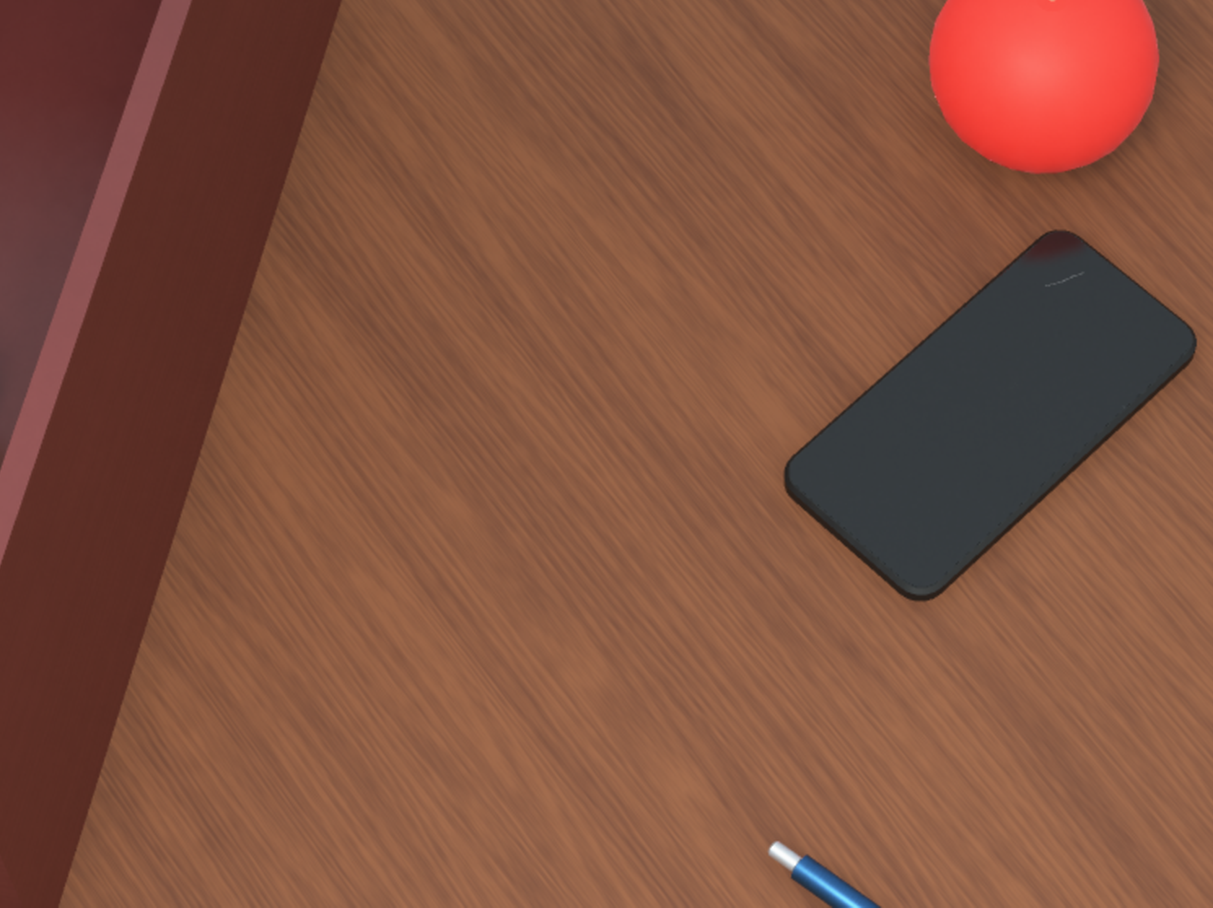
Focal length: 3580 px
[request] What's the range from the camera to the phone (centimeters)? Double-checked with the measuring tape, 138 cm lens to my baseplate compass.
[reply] 120.8 centimeters
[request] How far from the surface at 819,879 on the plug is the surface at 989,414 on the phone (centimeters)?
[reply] 17.7 centimeters
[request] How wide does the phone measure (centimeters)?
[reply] 6.9 centimeters
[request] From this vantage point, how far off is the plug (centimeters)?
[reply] 112.1 centimeters
